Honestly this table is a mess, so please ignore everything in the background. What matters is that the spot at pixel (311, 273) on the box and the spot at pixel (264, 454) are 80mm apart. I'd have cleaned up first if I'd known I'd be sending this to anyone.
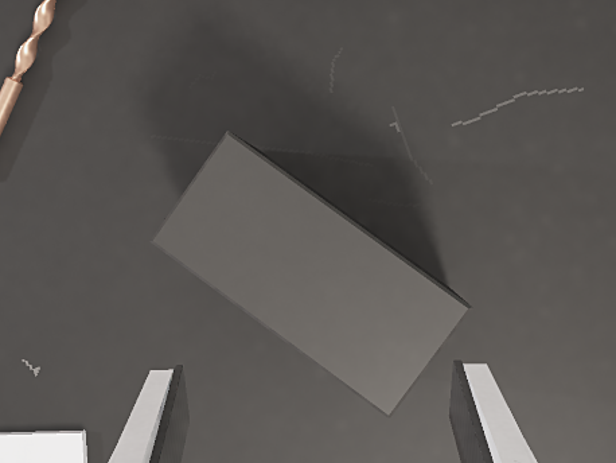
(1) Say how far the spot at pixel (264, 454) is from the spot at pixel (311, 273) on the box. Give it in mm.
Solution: 80mm
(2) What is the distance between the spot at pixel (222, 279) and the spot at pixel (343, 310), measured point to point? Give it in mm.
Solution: 29mm
